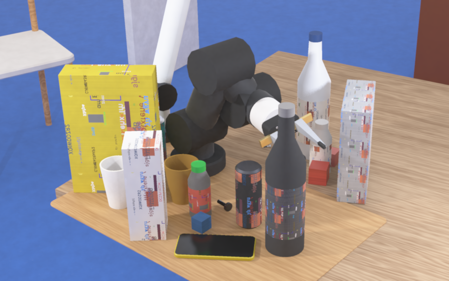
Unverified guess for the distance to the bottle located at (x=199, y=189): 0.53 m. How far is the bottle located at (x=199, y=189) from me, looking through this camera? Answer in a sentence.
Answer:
The bottle located at (x=199, y=189) has a depth from the camera of 1.55 m.
